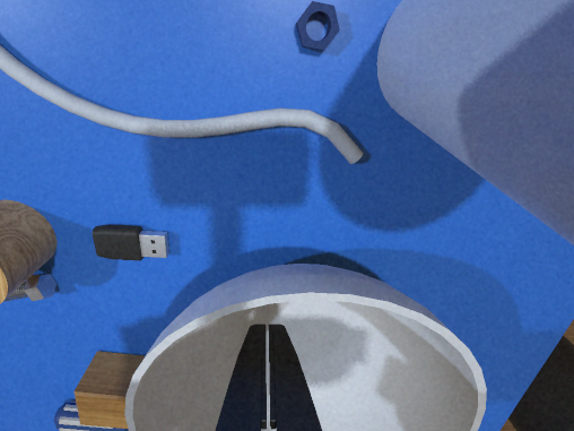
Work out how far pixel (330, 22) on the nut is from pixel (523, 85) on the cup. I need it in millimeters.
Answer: Looks like 83 mm.
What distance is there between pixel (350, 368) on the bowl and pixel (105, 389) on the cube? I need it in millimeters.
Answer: approx 135 mm
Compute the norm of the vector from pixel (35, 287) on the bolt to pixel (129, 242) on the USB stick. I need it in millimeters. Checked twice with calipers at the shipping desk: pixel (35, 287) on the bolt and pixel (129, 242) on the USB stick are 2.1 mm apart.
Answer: About 53 mm, going by the photo. Is 2.1 mm a typo?
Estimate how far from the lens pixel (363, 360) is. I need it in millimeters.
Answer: About 178 mm.
